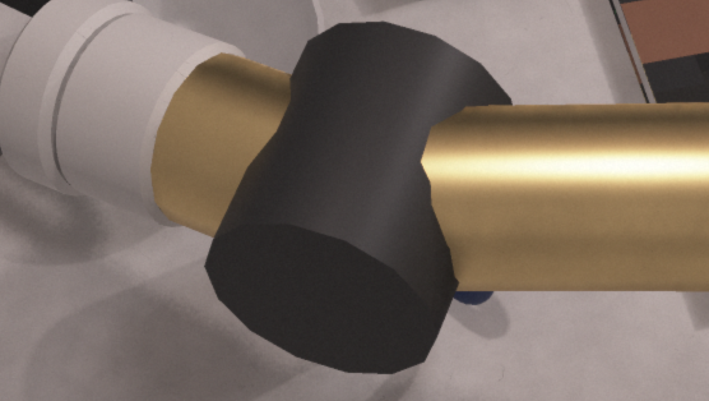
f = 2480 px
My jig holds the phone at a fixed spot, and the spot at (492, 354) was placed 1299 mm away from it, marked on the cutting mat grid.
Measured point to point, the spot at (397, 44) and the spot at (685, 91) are 424 mm apart.
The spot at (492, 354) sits 1299 mm from the camera.
